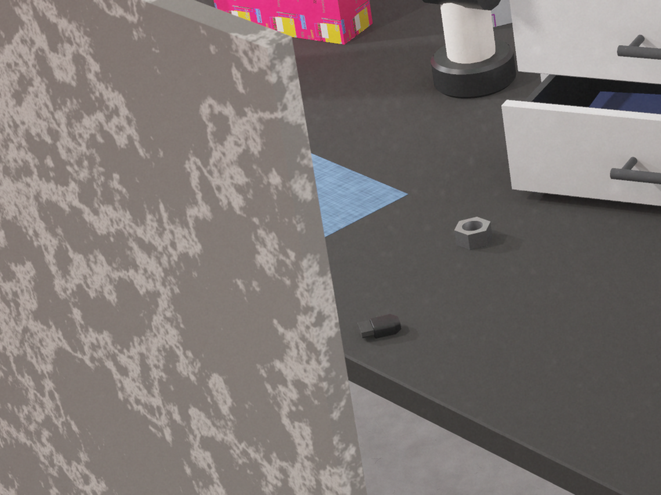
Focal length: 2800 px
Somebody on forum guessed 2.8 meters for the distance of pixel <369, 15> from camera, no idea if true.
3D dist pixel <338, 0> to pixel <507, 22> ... 0.2 meters
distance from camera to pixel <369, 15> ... 3.24 meters
